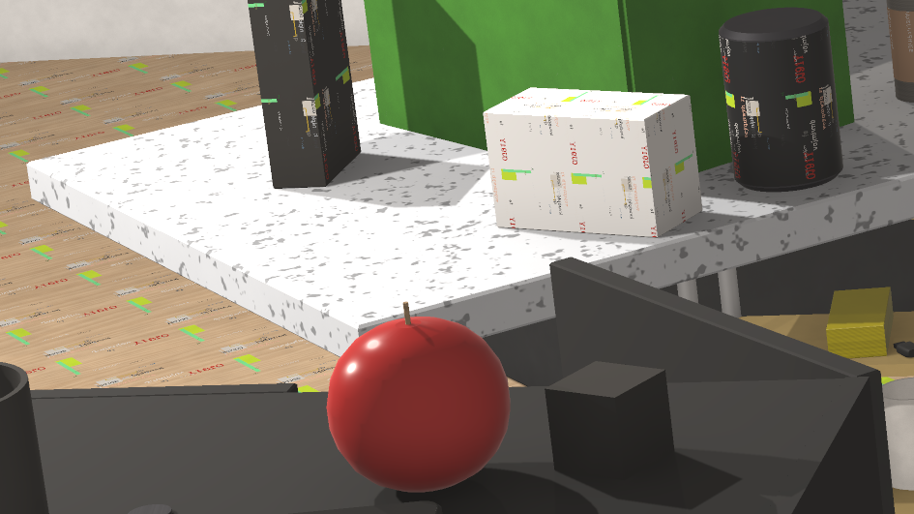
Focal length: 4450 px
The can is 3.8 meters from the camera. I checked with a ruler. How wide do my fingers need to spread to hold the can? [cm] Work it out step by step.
Distance from the camera ≈ 380.0 cm (as stated)
Endpoints: (727, 105), (835, 94)
Span in the image = sqrt((835 - 727)^2 + (105 - 94)^2) = 109 px
Actual span = distance from the camera * span in the image / focal length = 380.0 * 109 / 4450 = 9.3 cm
